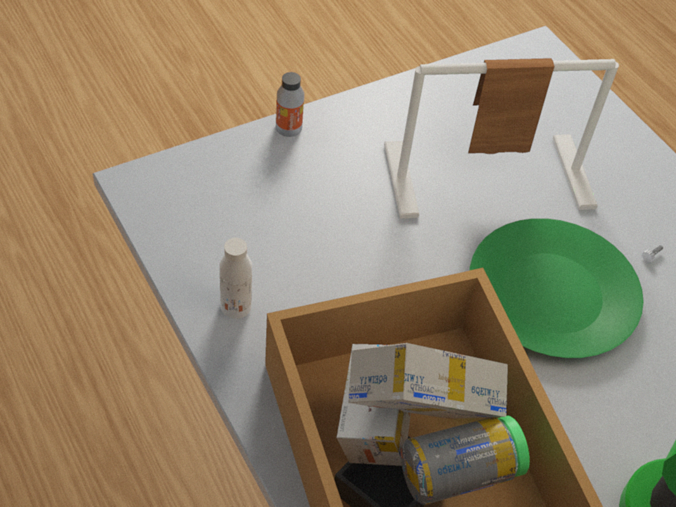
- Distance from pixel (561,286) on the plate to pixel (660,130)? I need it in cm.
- around 142.2 centimetres
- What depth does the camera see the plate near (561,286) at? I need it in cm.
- around 150.5 centimetres
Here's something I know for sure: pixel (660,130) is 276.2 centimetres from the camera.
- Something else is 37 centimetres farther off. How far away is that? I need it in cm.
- 313.2 centimetres
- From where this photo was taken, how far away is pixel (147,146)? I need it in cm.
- around 258.1 centimetres
